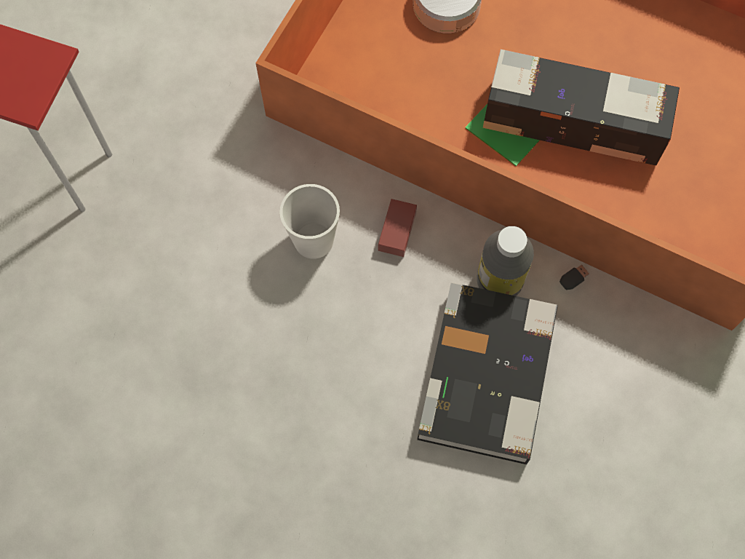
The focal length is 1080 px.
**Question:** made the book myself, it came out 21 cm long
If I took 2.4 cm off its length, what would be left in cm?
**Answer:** 18.6 cm.

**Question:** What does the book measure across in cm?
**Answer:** Around 14.1 cm.

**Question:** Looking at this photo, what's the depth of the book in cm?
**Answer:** Around 136.9 cm.

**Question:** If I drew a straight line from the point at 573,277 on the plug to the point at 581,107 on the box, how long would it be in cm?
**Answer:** Around 22.9 cm.

